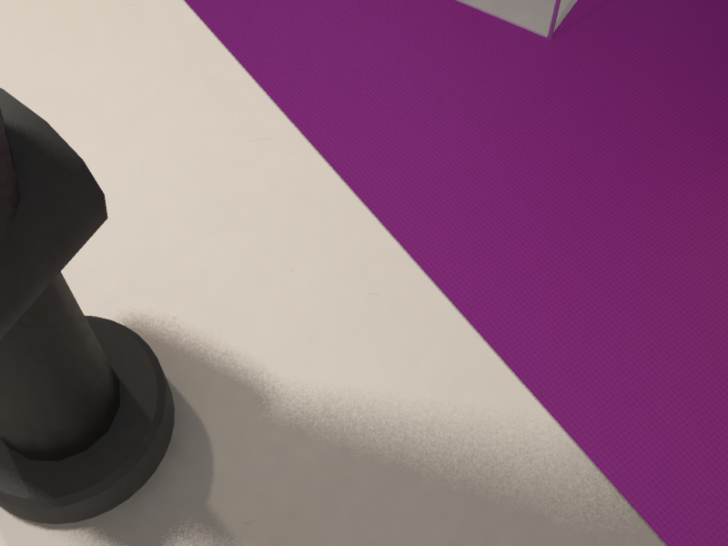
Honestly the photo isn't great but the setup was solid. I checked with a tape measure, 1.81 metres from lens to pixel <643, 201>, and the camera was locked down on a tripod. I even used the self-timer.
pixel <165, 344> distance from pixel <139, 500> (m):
0.1
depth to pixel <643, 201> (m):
1.81
